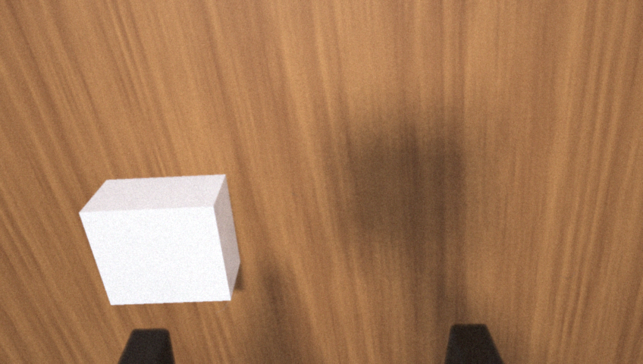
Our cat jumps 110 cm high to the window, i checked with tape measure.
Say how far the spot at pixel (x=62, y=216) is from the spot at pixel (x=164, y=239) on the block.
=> 6.8 cm
